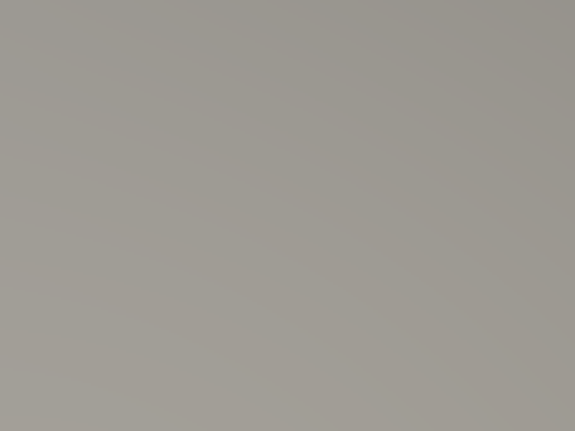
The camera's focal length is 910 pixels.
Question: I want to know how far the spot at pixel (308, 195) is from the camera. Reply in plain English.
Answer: The depth of the spot at pixel (308, 195) is 9 inches.

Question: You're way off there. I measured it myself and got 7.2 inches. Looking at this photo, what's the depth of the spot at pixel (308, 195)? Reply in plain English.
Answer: Along the camera's viewing axis, the spot at pixel (308, 195) is 7.2 inches out.

